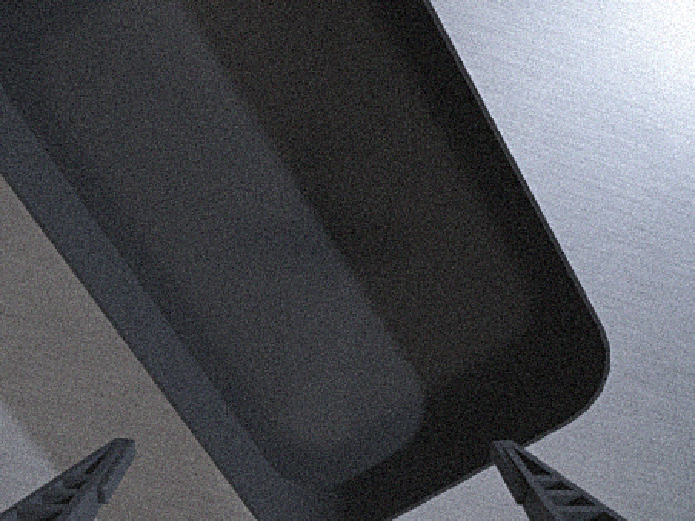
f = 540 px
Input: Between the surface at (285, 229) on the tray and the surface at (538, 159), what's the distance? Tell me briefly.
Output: That's roughly 135 mm.
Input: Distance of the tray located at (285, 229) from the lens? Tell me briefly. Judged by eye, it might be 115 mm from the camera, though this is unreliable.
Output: Depth: 278 mm.
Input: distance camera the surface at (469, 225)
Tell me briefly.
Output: 283 mm.
